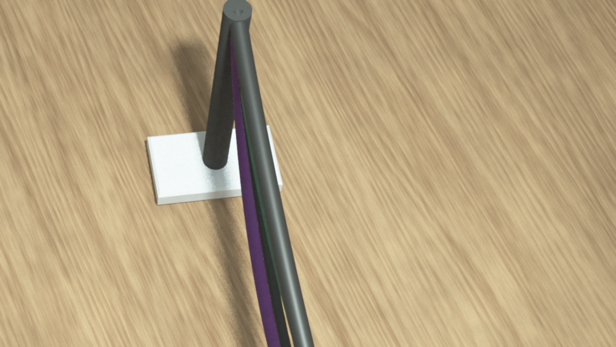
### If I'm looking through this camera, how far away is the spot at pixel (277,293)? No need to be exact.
about 96 cm

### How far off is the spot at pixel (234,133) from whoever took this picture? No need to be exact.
about 116 cm

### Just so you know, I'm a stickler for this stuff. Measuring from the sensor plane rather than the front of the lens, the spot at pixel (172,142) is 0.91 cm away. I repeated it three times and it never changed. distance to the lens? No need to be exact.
I think there's been a mix-up: it looks like 115 cm, not 0.91 cm.

